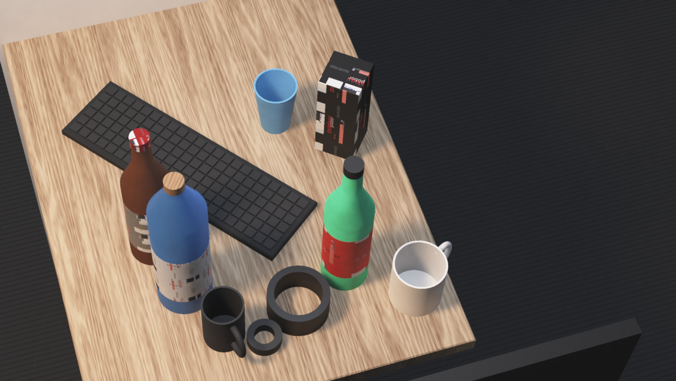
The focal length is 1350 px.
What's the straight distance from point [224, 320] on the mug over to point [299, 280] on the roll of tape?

0.13 m.

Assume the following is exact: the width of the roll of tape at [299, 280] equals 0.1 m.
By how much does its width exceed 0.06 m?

0.04 m.

